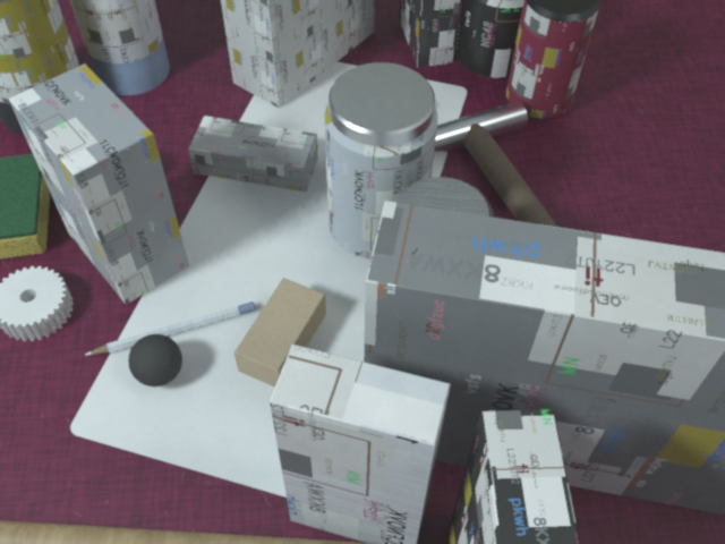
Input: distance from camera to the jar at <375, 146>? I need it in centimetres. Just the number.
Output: 58.5
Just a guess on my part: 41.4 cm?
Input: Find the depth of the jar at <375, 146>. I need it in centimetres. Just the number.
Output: 58.5
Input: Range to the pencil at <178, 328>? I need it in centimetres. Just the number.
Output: 64.2
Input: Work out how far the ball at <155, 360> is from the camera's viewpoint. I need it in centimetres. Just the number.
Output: 59
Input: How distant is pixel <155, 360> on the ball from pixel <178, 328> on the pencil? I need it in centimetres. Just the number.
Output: 5.6
